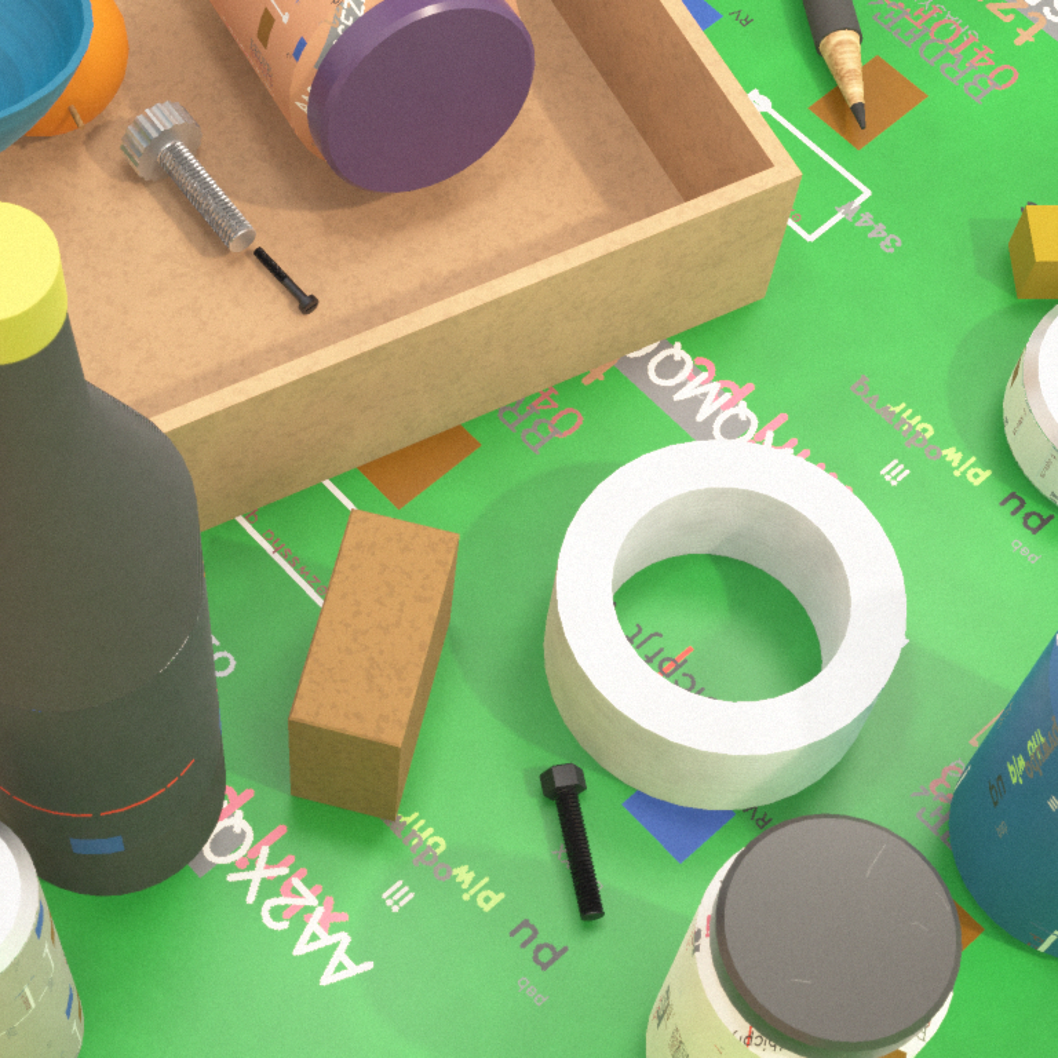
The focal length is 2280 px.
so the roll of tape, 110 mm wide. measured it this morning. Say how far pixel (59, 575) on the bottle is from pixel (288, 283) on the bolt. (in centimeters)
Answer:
30.2 cm
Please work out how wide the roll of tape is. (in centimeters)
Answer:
11 cm wide.
